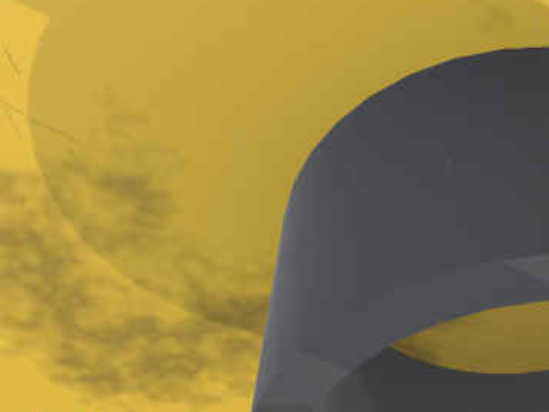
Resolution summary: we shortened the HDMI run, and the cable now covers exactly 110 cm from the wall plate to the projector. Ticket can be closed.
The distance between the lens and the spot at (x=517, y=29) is 13 cm.
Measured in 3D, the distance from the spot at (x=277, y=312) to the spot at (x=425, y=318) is 3 cm.
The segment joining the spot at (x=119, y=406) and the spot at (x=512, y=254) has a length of 13 cm.
